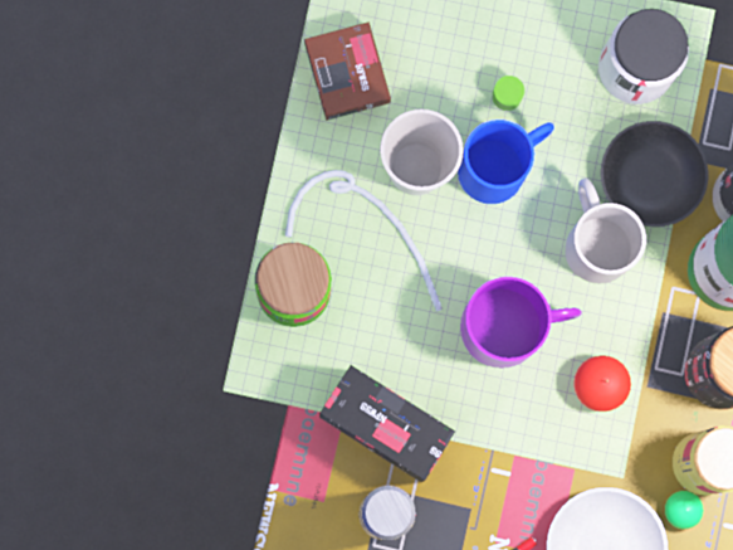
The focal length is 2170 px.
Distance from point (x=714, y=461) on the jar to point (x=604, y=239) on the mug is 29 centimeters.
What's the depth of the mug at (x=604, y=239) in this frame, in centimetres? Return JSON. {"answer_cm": 236}
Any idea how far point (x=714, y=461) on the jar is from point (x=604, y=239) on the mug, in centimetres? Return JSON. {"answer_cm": 29}
